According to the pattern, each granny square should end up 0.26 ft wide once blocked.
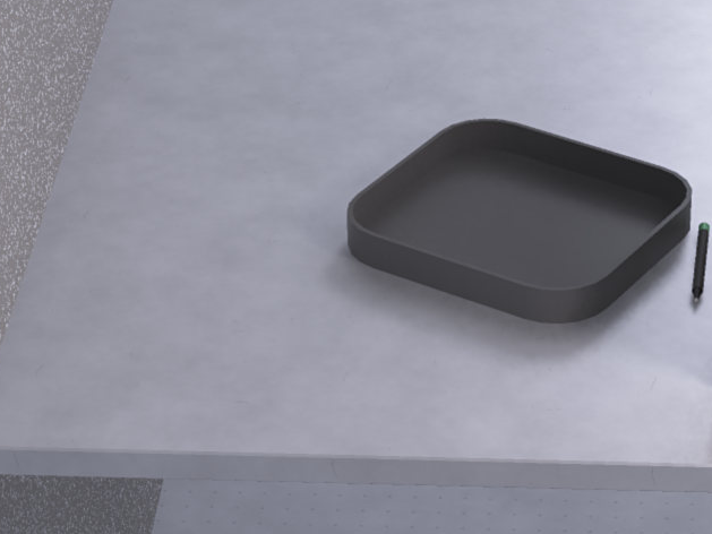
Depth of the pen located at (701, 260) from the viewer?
It's 8.9 ft away.
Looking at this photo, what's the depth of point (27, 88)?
I'd say 9 ft.
